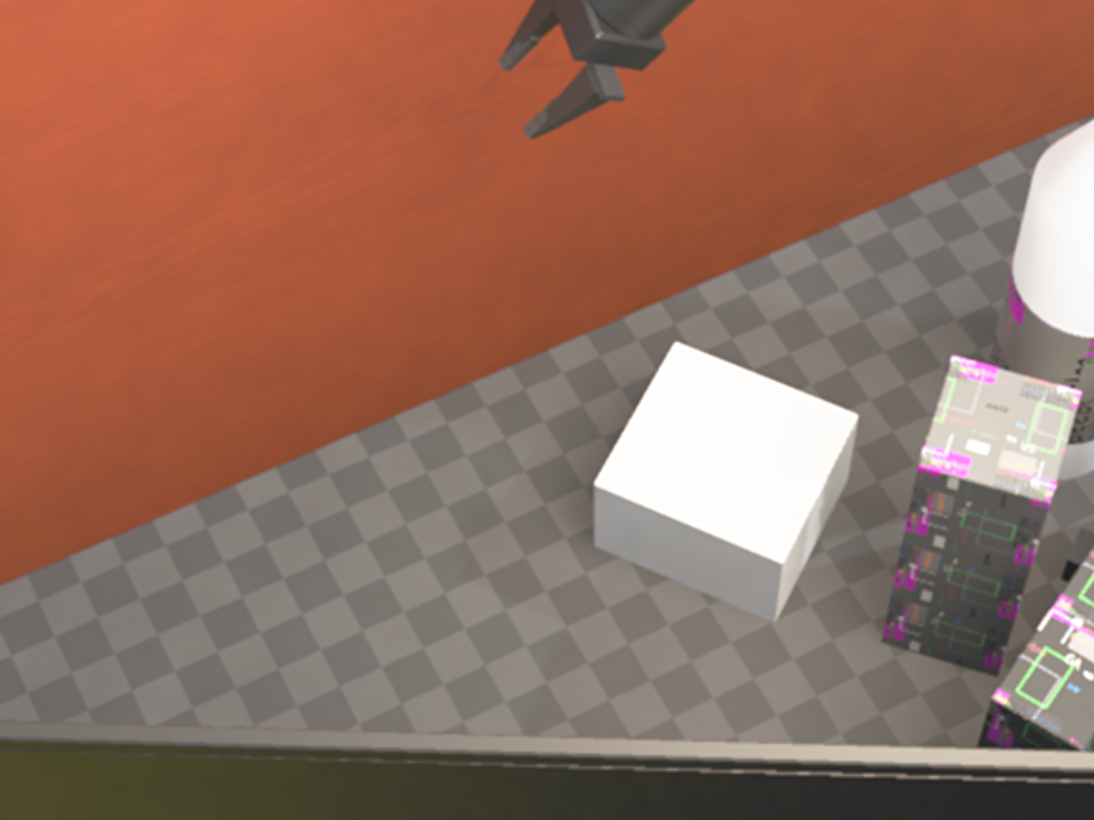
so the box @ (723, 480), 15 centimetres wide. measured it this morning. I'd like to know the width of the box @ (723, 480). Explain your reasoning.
Actual span ≈ 15.0 cm (from the question)
So the width is 15.0 cm.
